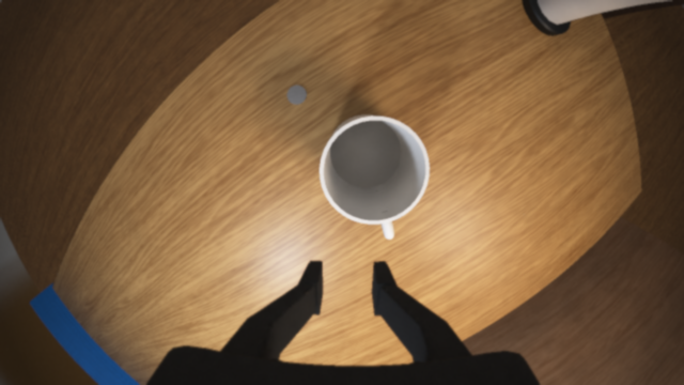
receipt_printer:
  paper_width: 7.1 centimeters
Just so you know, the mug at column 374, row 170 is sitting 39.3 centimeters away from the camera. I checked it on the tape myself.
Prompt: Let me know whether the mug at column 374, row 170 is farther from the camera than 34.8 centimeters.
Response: yes

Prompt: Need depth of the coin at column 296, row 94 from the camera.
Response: Depth: 36.3 centimeters.

